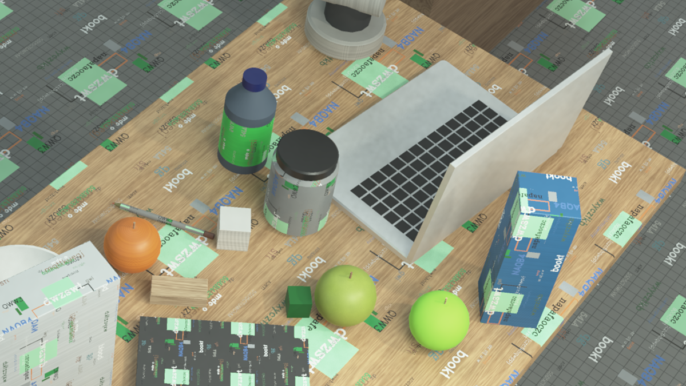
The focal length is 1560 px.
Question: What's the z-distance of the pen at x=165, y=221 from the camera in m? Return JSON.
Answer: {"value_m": 1.92}

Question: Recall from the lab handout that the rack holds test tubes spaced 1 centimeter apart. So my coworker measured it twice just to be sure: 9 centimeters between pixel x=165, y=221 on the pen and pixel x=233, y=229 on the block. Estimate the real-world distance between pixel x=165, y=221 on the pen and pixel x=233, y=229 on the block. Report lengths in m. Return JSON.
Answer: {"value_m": 0.09}

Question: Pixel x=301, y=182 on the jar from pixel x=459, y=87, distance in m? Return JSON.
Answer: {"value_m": 0.37}

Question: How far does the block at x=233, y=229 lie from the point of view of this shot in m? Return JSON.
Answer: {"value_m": 1.84}

